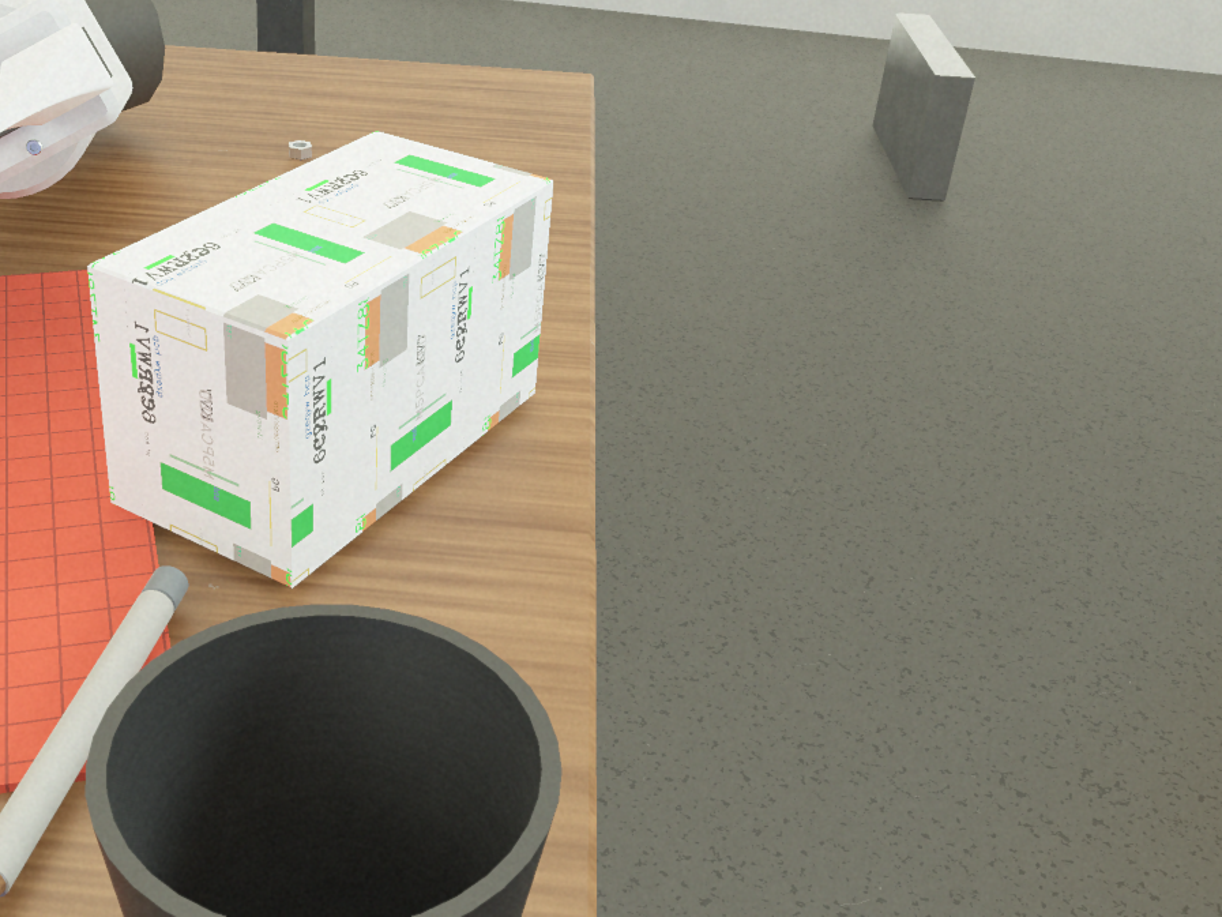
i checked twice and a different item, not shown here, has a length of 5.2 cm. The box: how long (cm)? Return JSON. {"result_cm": 14.1}
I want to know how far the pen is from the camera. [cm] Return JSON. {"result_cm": 30.1}
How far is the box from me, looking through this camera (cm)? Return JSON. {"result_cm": 33.7}
